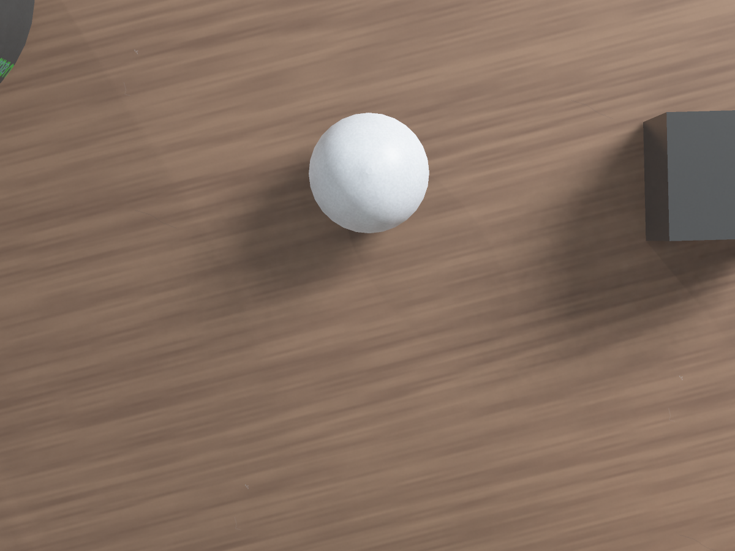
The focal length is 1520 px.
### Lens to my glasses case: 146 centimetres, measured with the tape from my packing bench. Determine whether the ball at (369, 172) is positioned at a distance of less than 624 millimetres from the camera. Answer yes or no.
Yes

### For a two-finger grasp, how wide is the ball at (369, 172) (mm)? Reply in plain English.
Close to 39 millimetres.

